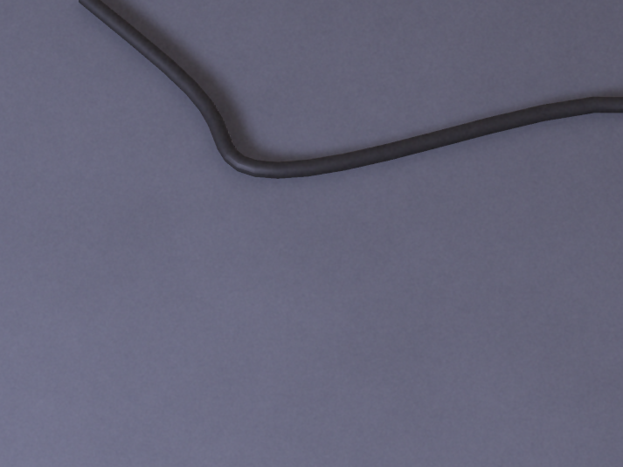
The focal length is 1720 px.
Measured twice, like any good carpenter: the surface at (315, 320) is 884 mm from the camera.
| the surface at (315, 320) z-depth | 884 mm |
